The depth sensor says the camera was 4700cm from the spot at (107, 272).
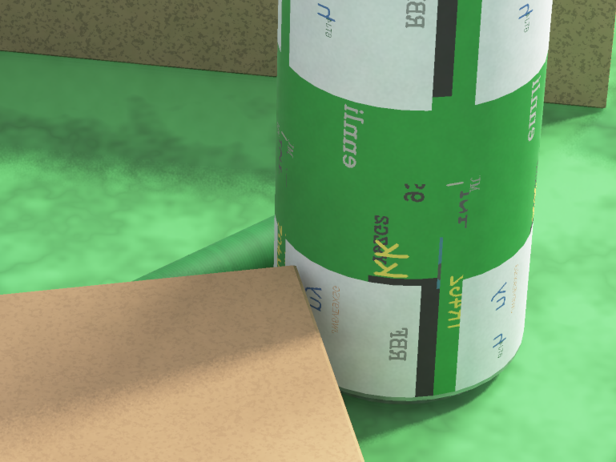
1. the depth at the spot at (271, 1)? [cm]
~62.5cm.
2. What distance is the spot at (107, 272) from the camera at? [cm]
It looks closer to 56.8cm, so I'd double-check that 4700cm.
